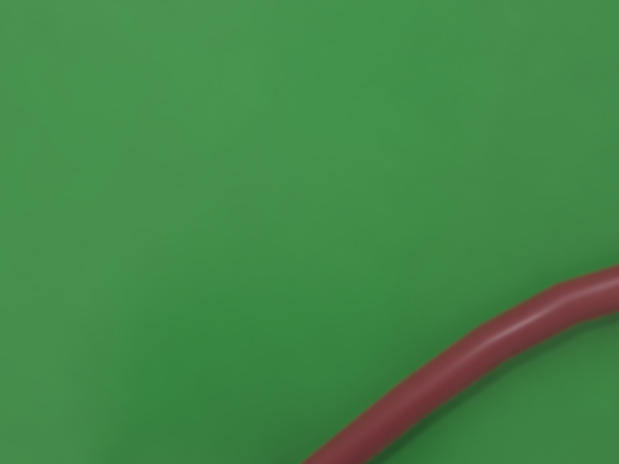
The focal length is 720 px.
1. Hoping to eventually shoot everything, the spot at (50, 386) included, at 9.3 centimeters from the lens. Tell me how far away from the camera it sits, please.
12.2 centimeters.
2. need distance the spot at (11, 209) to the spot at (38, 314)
1.9 centimeters.
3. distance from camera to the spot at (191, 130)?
11 centimeters.
